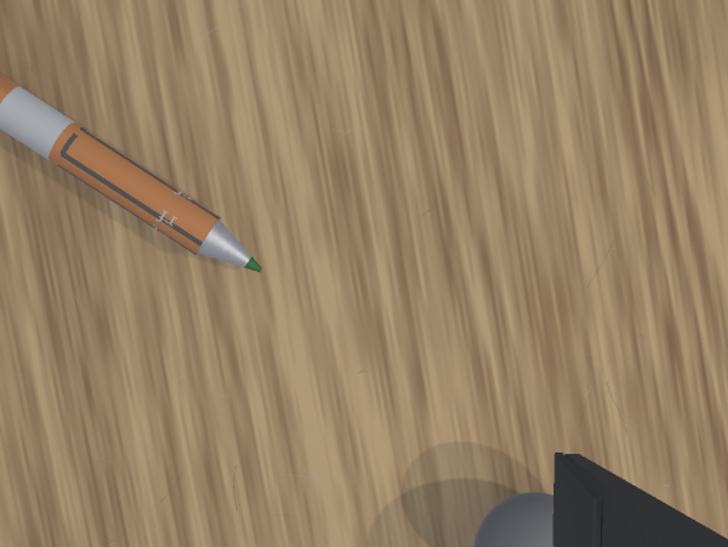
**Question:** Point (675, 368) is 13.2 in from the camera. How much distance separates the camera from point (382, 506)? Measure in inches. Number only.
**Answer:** 13.1

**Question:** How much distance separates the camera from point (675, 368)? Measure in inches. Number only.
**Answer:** 13.2

